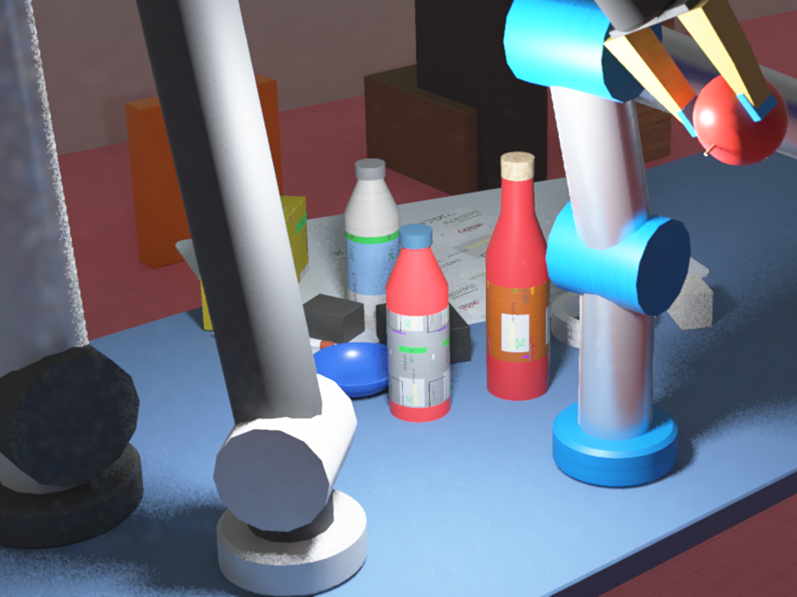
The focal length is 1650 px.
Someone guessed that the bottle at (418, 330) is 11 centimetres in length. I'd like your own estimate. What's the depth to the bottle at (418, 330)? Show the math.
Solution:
Physical size ~ 18.5 cm
Edges: (415, 223), (419, 422)
Size in pixels = sqrt((419 - 415)**2 + (422 - 223)**2) = 199 px
Depth = focal length * physical size / size in pixels = 1650 * 18.5 / 199 = 153.4 cm
